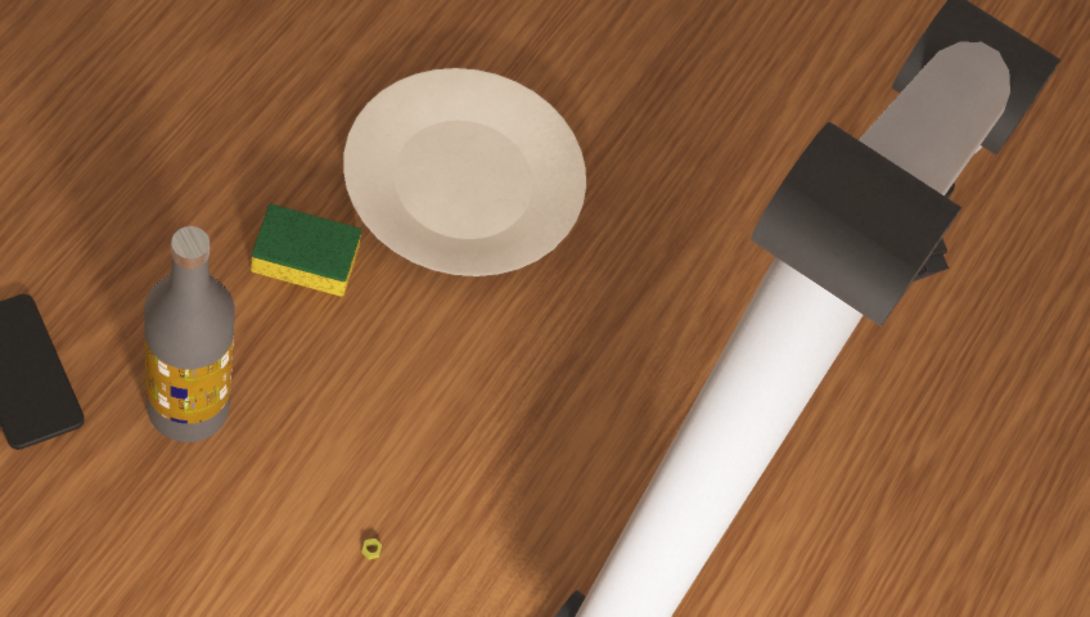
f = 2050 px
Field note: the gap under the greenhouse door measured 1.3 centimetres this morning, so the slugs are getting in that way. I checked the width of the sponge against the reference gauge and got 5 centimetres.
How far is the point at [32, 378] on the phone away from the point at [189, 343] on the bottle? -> About 18 centimetres.
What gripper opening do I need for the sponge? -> 5 centimetres.
